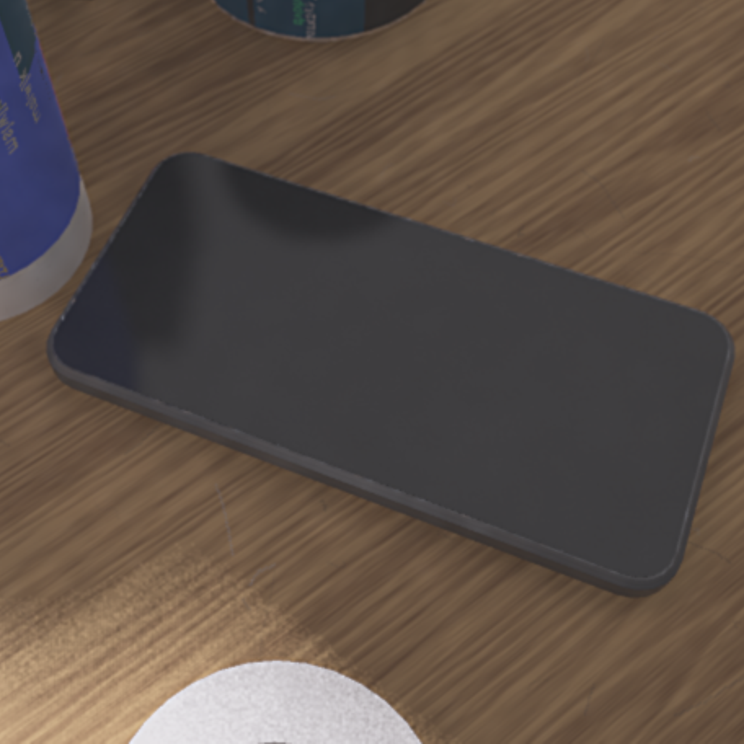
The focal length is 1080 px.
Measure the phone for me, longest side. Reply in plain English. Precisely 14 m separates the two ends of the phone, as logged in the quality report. It looks closer to 14.4cm, so I'd double-check that 14 m.
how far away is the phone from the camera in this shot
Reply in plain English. Depth: 23.8cm.
